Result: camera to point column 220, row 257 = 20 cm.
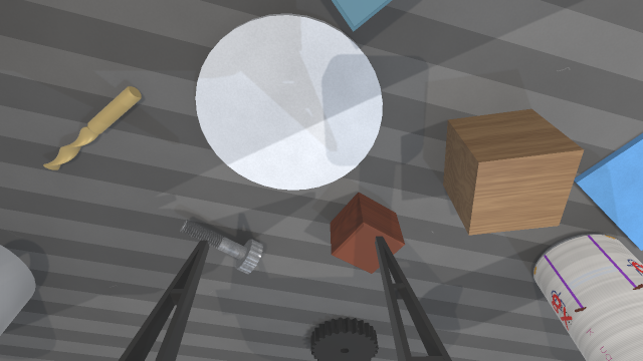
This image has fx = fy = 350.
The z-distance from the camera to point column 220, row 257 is 20 cm.
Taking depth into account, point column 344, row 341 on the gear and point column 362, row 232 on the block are 11 cm apart.
